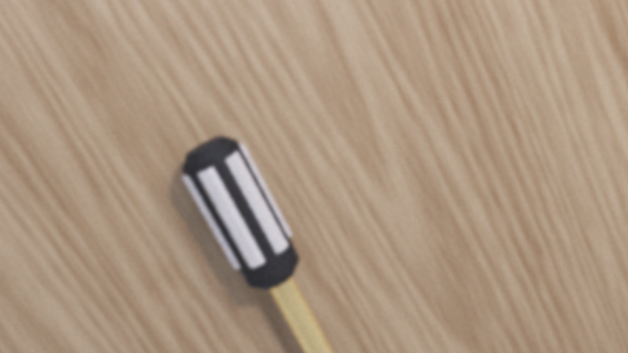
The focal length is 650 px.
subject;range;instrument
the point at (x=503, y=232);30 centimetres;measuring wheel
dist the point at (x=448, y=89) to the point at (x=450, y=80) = 0.4 centimetres
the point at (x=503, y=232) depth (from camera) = 30 centimetres
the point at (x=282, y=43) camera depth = 26.1 centimetres
